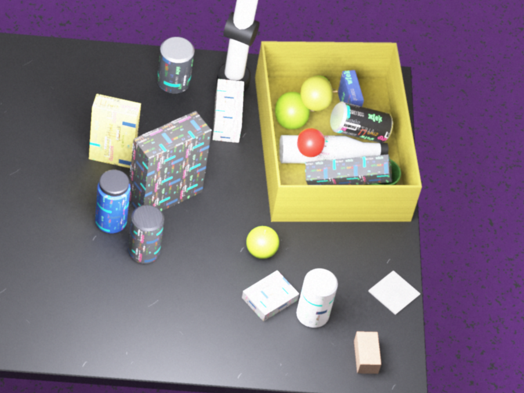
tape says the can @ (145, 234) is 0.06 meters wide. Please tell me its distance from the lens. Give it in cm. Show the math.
Real size ≈ 6.0 cm (your figure)
Edges: (130, 232), (161, 236)
Size in the image = sqrt((161 - 130)^2 + (236 - 232)^2) = 31 px
Focal length ≈ 1770 px
Distance = focal length * real size / size in the image = 1770 * 6.0 / 31 = 342.6 cm
